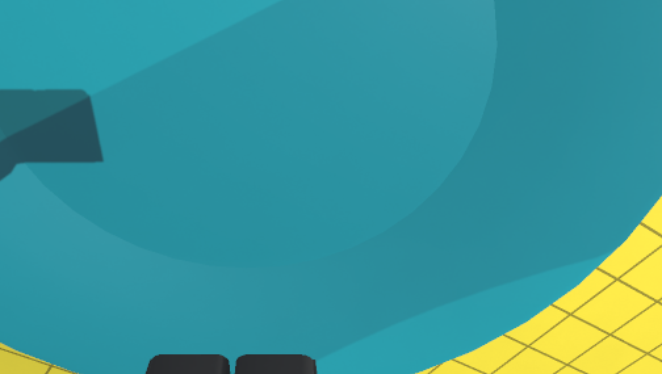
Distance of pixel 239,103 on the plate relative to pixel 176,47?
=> Looks like 0.9 in.
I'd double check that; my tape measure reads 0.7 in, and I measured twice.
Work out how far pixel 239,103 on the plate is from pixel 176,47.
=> It's 0.7 in, as stated.
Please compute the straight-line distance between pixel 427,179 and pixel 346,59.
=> I get 1.5 in.
